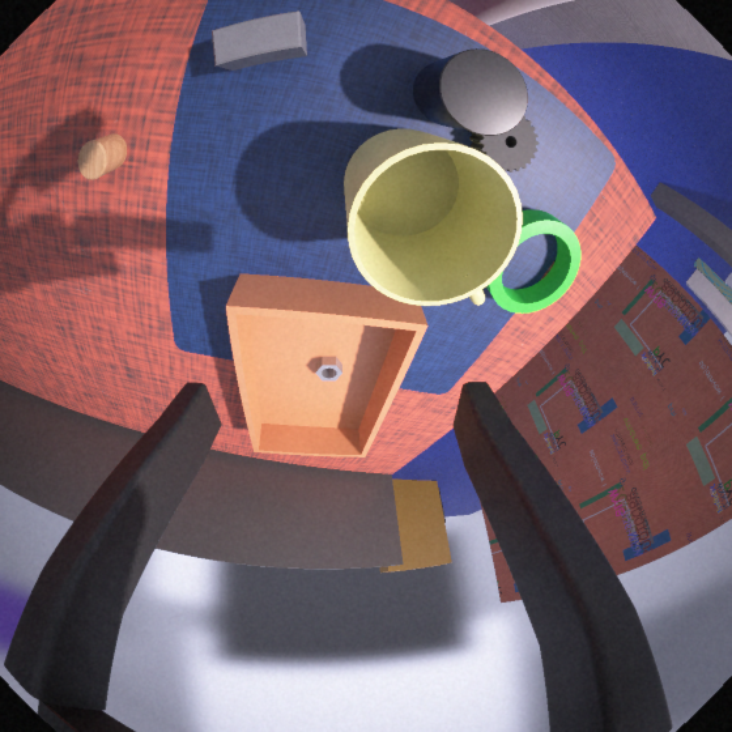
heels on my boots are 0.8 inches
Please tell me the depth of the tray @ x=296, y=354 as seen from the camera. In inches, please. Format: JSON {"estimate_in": 12.3}
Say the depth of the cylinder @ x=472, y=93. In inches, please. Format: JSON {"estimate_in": 3.9}
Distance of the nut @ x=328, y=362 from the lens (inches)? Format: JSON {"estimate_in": 12.3}
